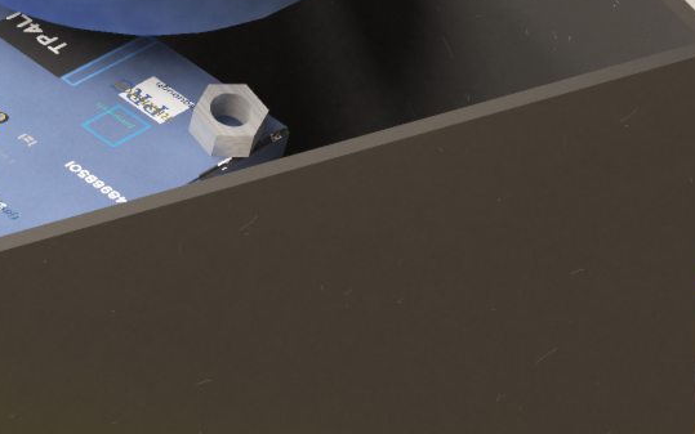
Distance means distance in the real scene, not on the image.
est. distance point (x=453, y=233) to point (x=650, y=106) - 5.3 centimetres.
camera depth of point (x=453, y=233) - 92.6 centimetres.
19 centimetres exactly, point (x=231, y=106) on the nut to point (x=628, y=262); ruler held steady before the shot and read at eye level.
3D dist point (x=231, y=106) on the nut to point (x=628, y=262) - 19 centimetres.
